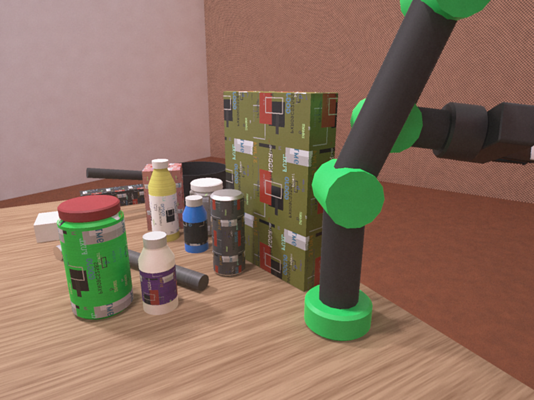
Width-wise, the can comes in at 0.05 metres.
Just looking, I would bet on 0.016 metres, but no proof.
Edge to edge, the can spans 0.05 metres.
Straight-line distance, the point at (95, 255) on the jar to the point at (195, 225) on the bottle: 0.225 metres.
